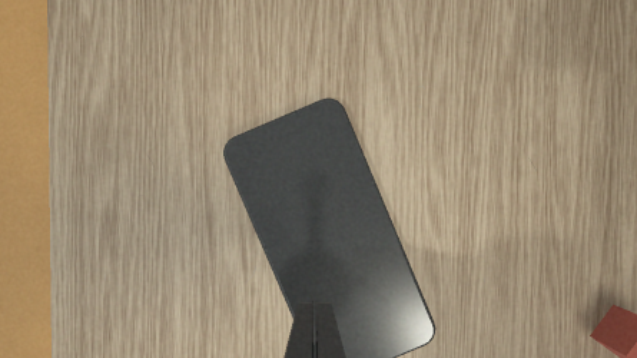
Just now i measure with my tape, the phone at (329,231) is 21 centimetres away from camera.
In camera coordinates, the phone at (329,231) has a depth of 21 centimetres.
